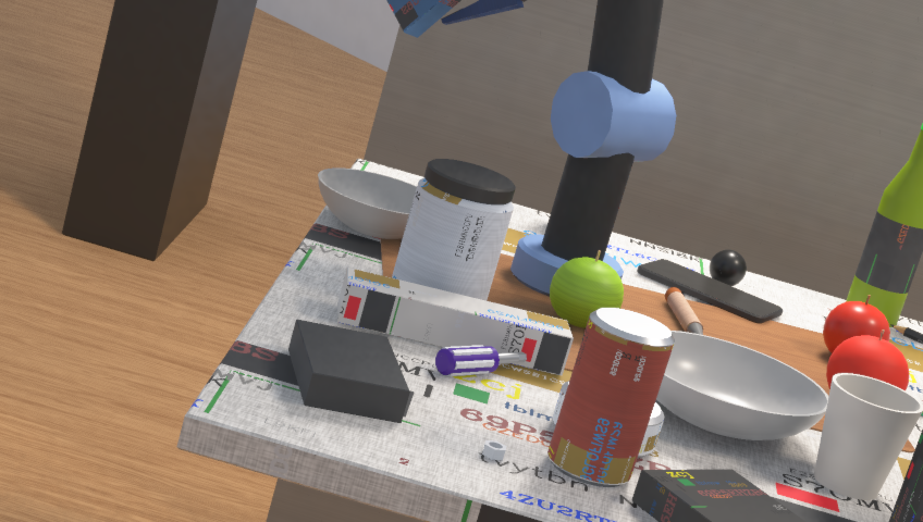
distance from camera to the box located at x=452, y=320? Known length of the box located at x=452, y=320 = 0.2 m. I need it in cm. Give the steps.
Actual size ≈ 20.0 cm (your figure)
Edge pixels: (339, 294), (569, 349)
Size in pixels = √((569 − 339)² + (349 − 294)²) = 236 px
Focal length ≈ 2020 px
Distance from the camera = focal length × actual size / size in pixels = 2020 × 20.0 / 236 = 171.2 cm
